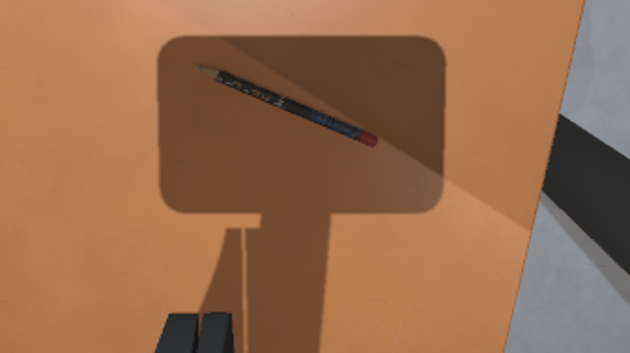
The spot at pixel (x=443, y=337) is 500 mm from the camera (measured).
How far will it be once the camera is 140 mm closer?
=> 360 mm
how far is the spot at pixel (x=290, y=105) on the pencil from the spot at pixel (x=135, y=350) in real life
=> 199 mm
